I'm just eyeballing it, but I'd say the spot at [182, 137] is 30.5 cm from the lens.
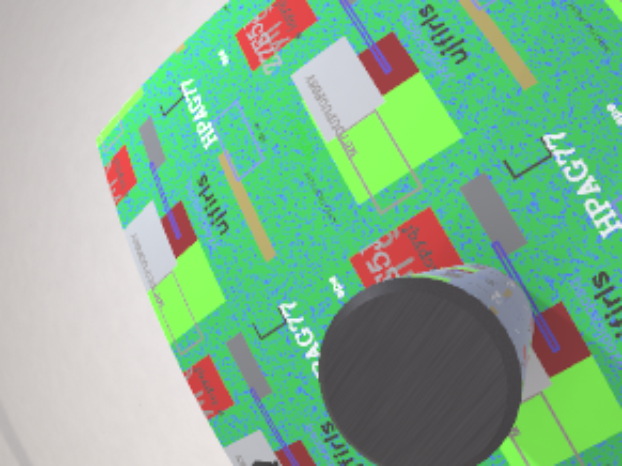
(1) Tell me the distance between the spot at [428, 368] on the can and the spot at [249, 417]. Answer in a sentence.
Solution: As the crow flies, the spot at [428, 368] on the can to the spot at [249, 417] is 21.6 cm.
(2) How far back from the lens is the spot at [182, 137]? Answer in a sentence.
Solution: Relative to the camera, the spot at [182, 137] sits at a depth of 34.4 cm.
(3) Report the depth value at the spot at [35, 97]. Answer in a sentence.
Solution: The spot at [35, 97] is at a depth of 163.4 cm.
